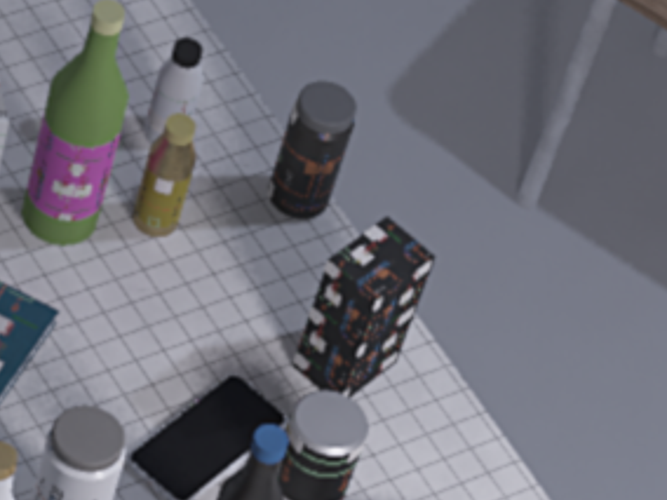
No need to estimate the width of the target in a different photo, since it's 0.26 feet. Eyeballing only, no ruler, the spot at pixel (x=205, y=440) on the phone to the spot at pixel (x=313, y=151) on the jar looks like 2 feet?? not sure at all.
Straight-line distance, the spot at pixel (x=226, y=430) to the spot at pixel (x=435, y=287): 5 feet.
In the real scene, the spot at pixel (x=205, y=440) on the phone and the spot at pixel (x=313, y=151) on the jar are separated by 1 foot, point to point.
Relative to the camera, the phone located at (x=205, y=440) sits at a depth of 12 feet.
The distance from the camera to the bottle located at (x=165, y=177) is 12 feet.
